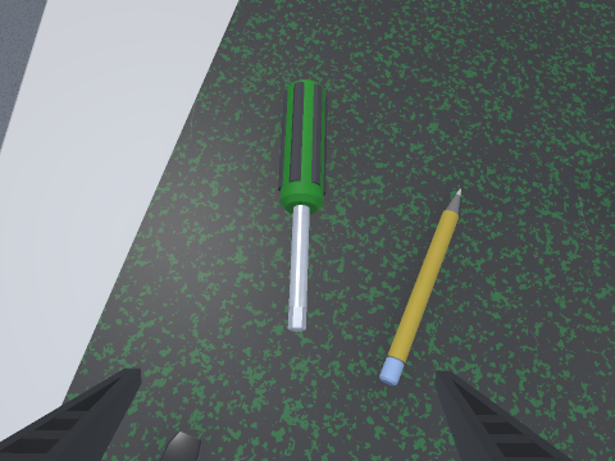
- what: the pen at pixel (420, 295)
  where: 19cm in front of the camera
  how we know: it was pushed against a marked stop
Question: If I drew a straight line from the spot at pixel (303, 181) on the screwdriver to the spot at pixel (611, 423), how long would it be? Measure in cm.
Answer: 14.7

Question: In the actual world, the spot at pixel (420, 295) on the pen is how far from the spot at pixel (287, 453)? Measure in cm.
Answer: 7.5

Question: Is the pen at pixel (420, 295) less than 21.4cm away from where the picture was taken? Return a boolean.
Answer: True

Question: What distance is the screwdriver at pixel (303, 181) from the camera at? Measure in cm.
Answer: 19.5

